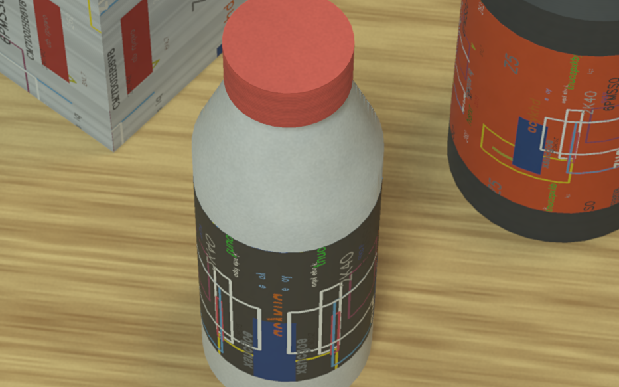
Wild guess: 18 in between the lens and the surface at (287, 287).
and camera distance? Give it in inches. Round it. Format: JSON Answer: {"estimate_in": 22}
